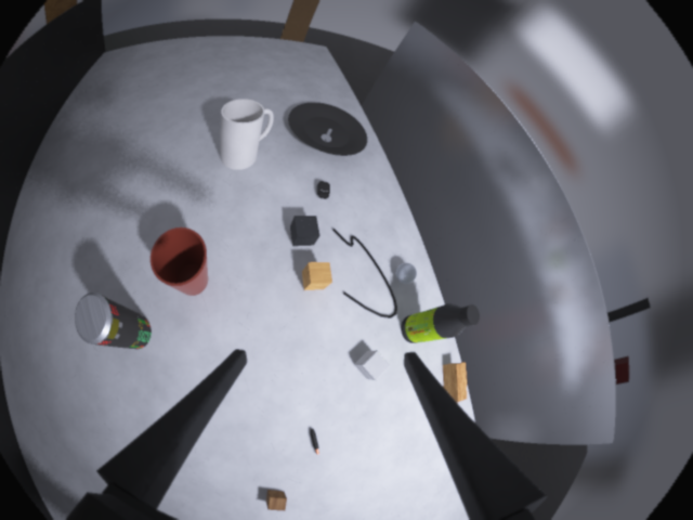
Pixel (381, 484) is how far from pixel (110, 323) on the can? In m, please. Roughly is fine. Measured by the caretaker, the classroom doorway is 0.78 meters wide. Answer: Around 0.46 meters, point to point.
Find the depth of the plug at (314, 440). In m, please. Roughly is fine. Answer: Maybe 0.29 meters.
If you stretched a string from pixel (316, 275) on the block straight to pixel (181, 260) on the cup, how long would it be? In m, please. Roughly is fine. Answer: Close to 0.2 meters.
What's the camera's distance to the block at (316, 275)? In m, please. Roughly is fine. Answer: Looks like 0.36 meters.
